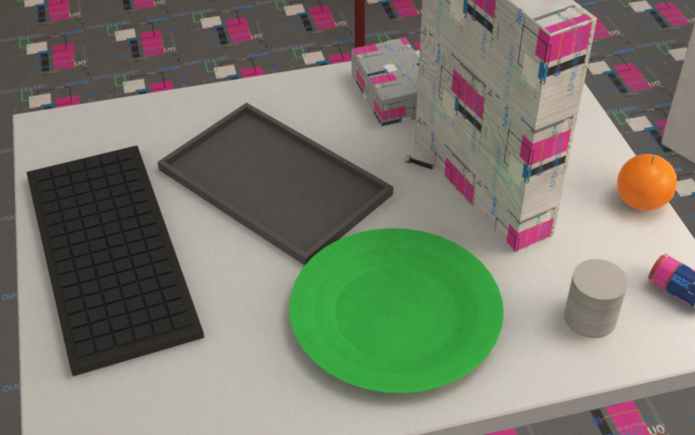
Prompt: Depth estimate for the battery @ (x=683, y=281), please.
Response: 99.3 cm.

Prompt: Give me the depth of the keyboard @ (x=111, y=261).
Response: 103.9 cm.

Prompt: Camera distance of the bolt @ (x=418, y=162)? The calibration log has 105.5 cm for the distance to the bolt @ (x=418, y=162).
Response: 105.5 cm.

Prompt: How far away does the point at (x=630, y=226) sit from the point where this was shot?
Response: 99.2 cm.

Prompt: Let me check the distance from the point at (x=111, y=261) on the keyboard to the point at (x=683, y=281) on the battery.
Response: 53.5 cm.

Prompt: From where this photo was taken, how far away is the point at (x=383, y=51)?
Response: 114.4 cm.

